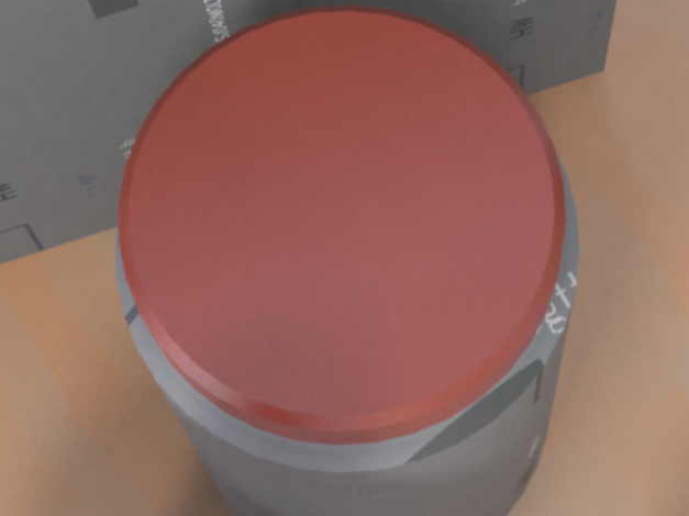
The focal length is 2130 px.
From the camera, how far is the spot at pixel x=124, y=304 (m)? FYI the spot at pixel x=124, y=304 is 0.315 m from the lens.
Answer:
0.315 m
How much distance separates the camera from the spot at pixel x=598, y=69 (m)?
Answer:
0.438 m
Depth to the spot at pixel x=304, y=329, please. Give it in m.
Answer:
0.295 m
